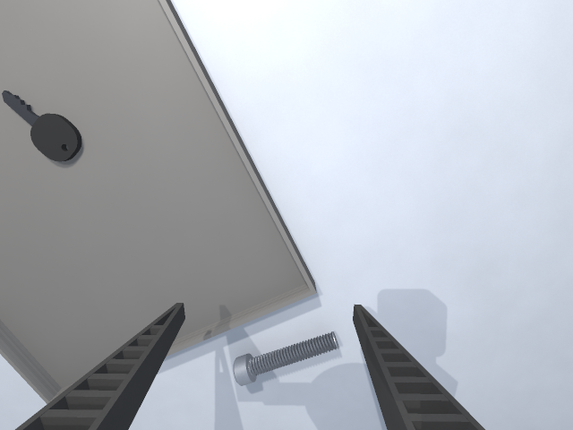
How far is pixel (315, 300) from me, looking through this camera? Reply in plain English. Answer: I'd say 189 mm.
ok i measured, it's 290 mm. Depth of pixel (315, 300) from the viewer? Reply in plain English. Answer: That's 290 mm.
